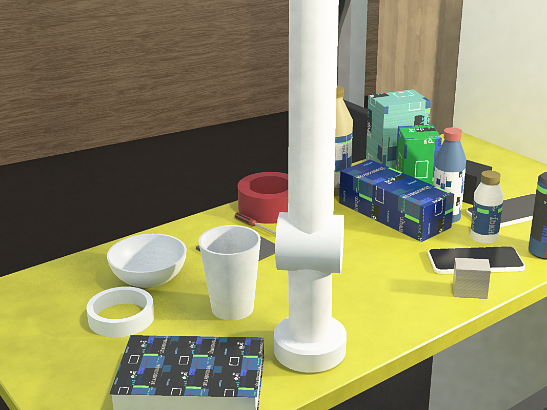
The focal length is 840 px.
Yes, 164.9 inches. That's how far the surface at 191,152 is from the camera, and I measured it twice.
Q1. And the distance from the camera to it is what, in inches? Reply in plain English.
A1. It's 164.9 inches away.

